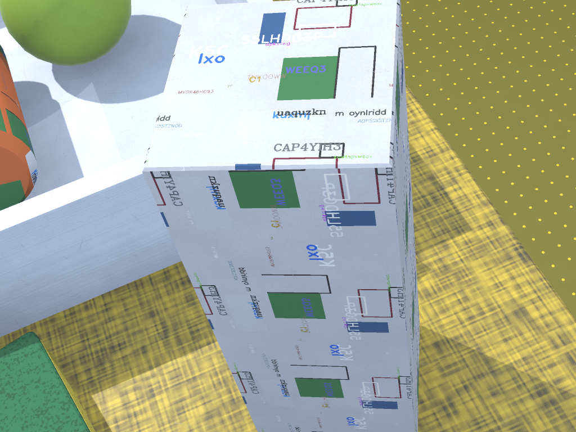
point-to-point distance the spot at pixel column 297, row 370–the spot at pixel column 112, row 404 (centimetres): 13.8
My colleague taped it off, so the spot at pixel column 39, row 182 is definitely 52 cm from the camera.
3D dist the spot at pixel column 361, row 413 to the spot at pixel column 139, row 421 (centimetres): 12.4
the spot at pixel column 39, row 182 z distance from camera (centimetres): 52
